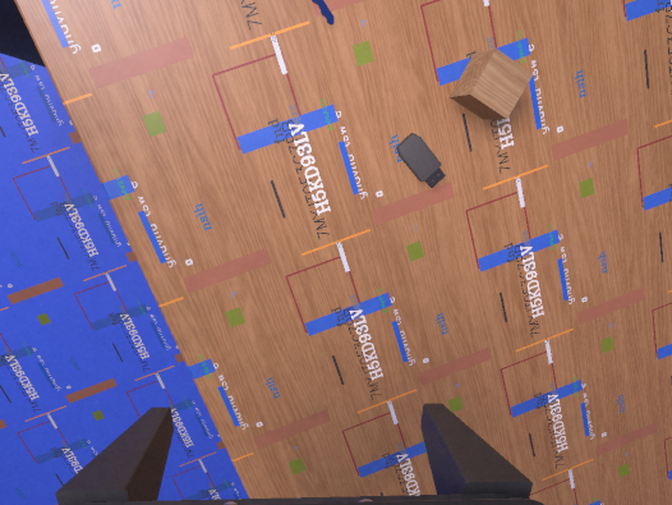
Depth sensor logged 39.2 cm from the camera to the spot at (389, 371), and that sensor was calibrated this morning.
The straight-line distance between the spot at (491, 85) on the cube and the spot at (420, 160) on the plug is 6.5 cm.
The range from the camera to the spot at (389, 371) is 39.2 cm.
